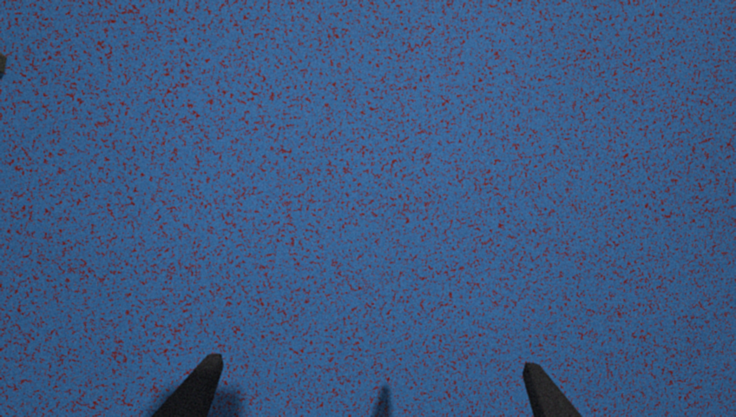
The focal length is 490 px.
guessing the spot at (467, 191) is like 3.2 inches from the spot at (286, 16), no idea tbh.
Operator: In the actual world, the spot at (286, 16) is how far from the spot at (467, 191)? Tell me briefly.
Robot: Just about 4 inches.
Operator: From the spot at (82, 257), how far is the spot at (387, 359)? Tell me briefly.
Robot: It's about 5.1 inches.
